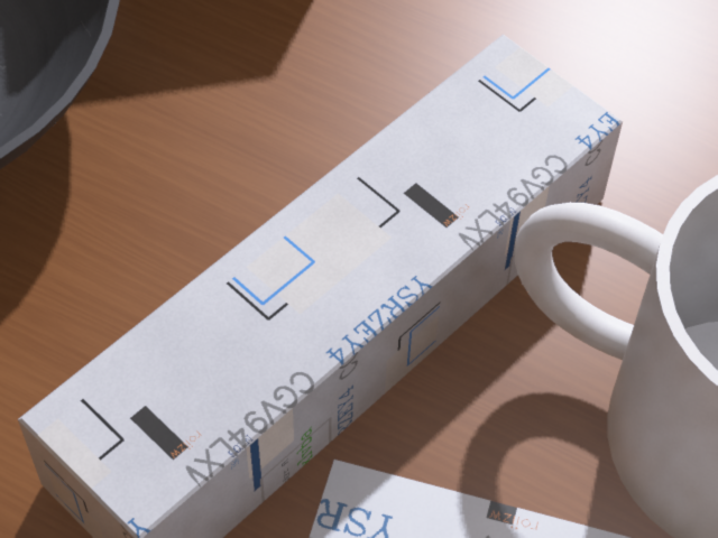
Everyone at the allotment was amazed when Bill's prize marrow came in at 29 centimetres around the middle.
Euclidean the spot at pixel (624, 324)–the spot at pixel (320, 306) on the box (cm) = 8.4
